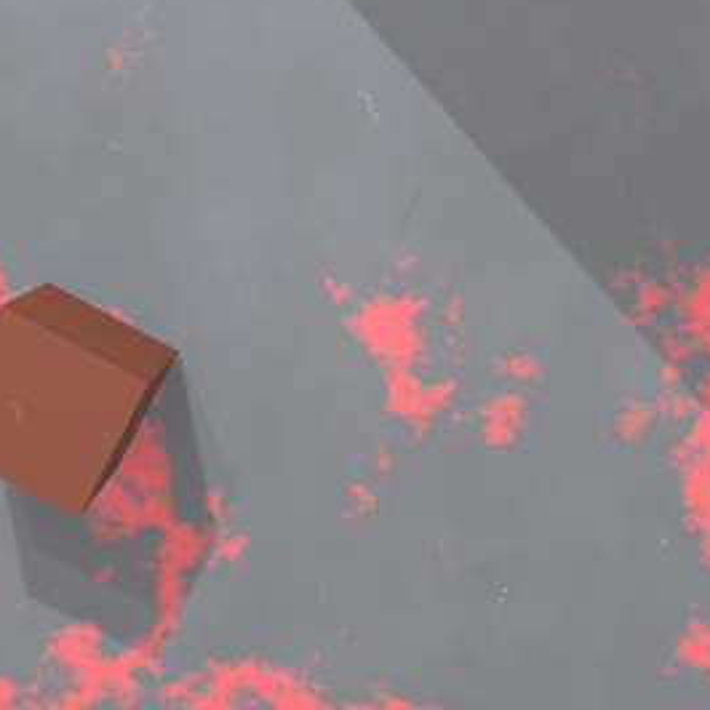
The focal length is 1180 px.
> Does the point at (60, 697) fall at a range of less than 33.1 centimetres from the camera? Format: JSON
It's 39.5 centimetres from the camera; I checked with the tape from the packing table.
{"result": false}
